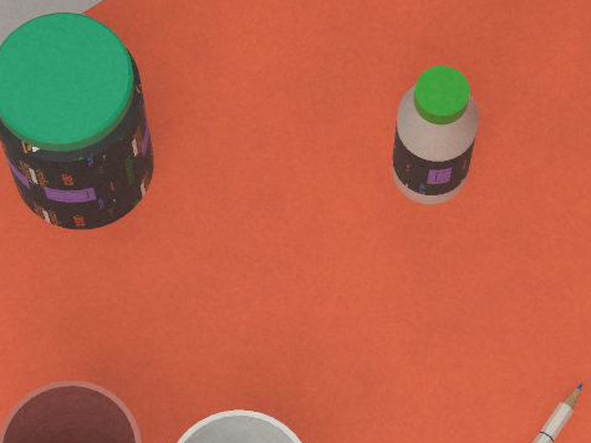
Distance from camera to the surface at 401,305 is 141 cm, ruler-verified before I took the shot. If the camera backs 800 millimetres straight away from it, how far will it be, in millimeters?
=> That would be 2210 millimetres.
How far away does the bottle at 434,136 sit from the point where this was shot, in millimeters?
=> 1336 millimetres.
